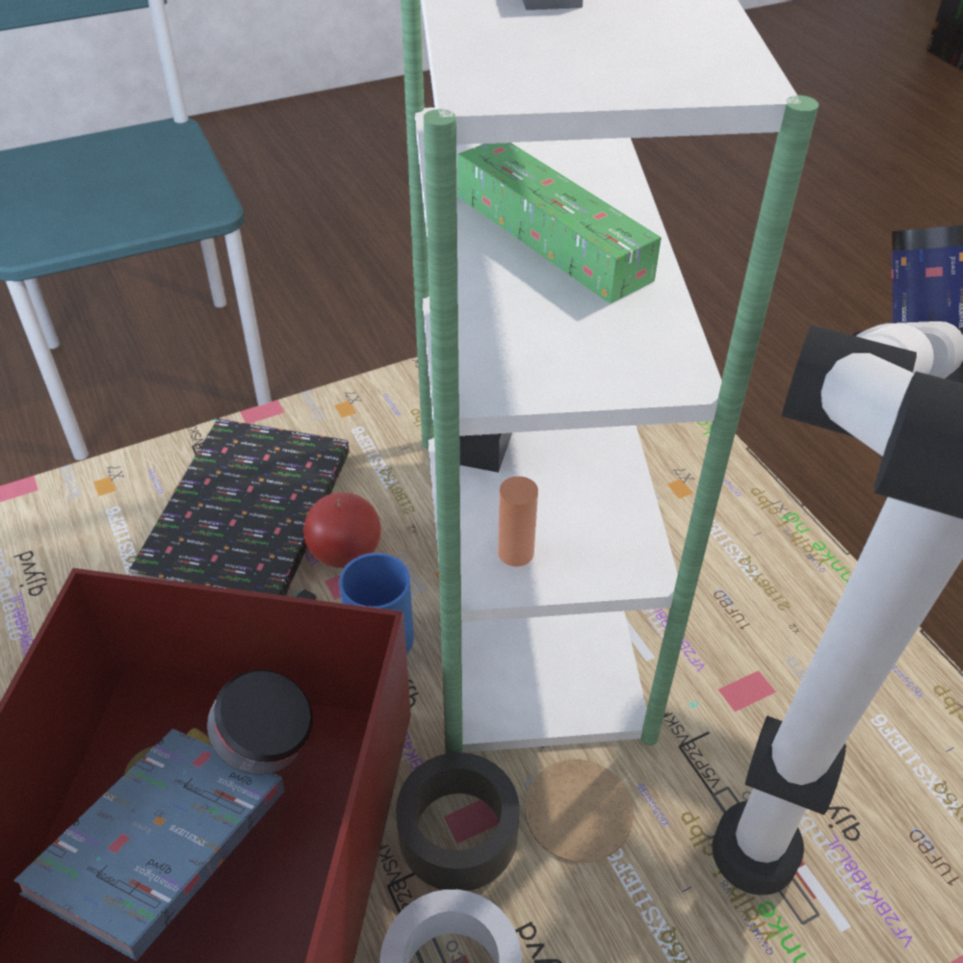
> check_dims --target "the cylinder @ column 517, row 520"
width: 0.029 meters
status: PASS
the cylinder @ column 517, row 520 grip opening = 0.029 meters
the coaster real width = 0.098 meters
